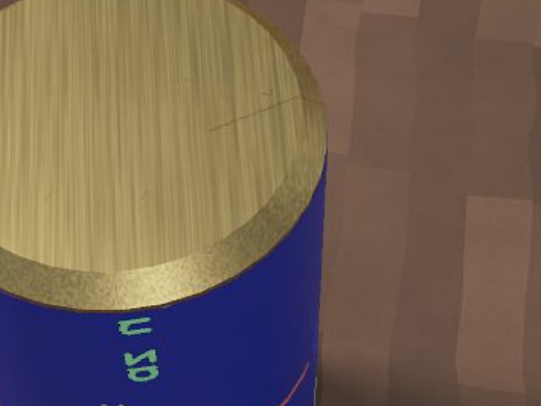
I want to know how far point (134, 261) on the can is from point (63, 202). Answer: approximately 1.5 cm
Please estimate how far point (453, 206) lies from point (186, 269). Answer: approximately 16.4 cm
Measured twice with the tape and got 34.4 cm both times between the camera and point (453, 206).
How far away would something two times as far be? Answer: 68.8 cm
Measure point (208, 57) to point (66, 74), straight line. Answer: approximately 2.2 cm
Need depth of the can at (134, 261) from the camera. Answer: approximately 19.5 cm
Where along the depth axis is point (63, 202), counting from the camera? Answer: approximately 20 cm
